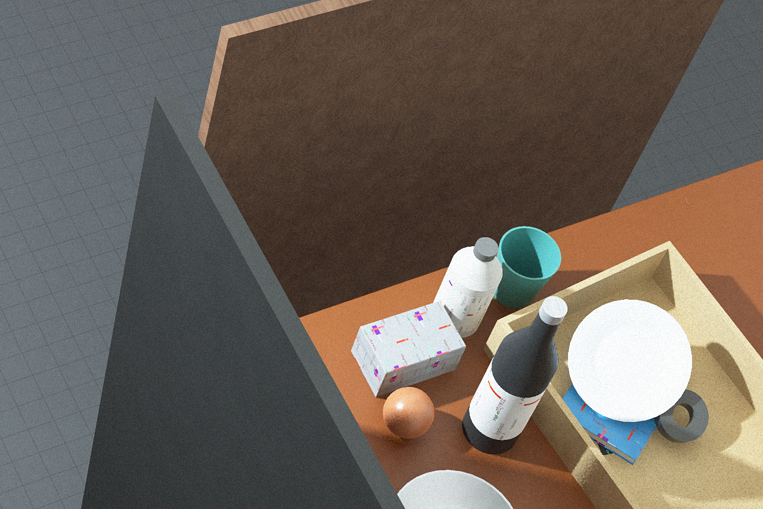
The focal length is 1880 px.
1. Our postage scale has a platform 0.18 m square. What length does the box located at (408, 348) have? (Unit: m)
0.14 m
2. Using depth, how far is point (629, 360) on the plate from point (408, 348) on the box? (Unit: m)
0.31 m
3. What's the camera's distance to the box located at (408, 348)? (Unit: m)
2.43 m
